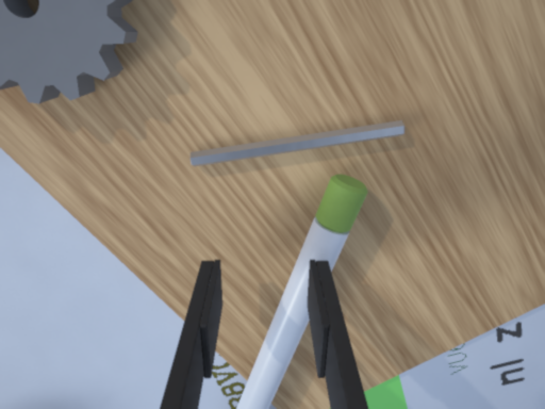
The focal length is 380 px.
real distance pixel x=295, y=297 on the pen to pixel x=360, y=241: 2.6 cm
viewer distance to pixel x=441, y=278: 12.4 cm
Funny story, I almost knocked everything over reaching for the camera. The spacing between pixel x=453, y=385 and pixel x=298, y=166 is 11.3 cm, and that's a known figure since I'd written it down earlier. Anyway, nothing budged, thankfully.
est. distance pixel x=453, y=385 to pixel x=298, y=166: 11.3 cm
